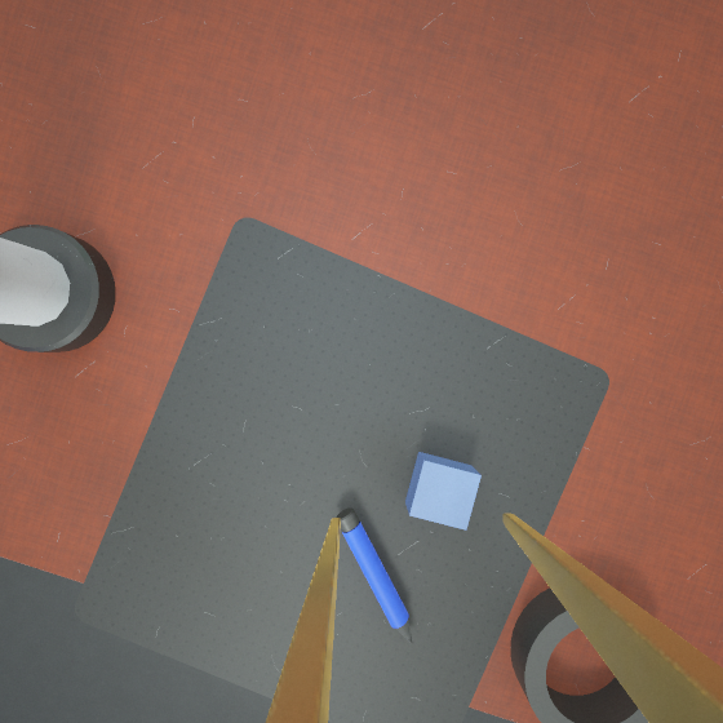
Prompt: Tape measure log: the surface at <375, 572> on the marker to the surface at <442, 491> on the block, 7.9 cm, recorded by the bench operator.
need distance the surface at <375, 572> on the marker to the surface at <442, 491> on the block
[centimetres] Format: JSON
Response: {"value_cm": 7.9}

